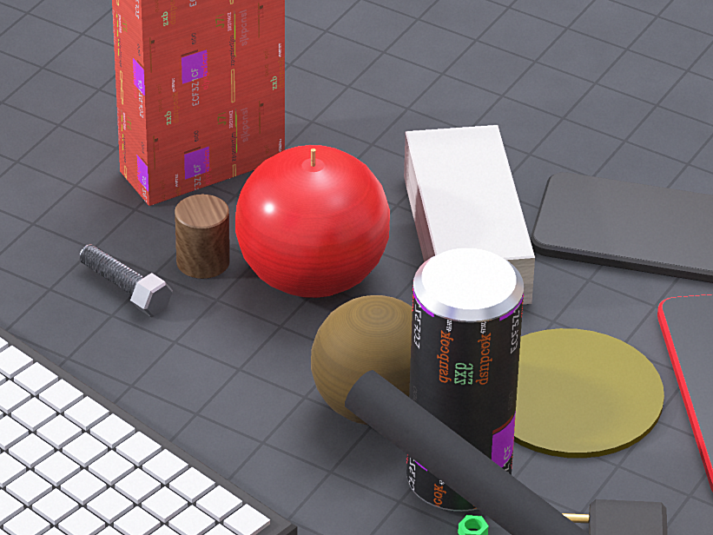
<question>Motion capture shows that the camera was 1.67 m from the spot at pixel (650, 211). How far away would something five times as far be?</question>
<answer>8.35 m.</answer>
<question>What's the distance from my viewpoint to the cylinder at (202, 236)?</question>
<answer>1.61 m.</answer>
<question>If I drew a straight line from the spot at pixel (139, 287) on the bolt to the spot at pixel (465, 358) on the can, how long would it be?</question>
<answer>0.24 m.</answer>
